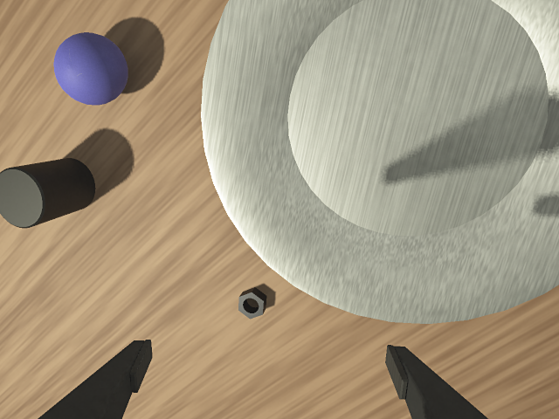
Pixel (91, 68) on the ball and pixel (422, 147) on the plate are 18.1cm apart.
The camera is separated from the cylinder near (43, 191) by 23.6cm.
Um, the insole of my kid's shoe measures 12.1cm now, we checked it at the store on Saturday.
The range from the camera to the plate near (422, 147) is 22.9cm.
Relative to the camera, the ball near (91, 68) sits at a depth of 22.4cm.
